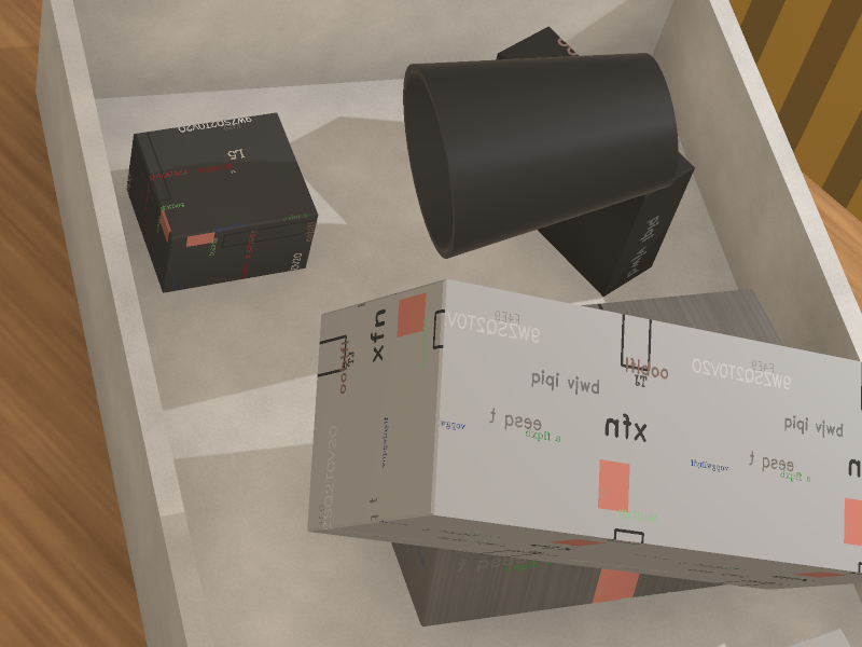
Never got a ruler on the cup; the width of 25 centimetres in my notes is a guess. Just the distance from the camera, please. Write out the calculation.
Real span ≈ 6.6 cm
Edges: (530, 59), (554, 223)
Apparent span = √((554 - 530)² + (223 - 59)²) = 166 px
Focal length ≈ 2320 px
Depth = focal length × real span / apparent span = 2320 × 6.6 / 166 = 92.2 cm
